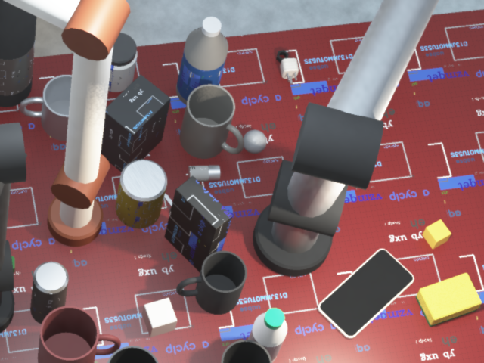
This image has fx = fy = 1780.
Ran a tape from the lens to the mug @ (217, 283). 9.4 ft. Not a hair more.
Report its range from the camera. 9.4 ft
